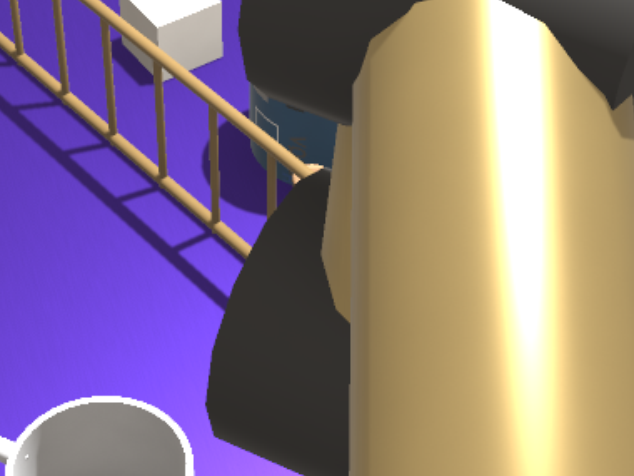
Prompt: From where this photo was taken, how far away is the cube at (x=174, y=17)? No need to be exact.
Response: About 40 inches

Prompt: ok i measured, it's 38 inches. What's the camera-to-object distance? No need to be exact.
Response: 38 inches

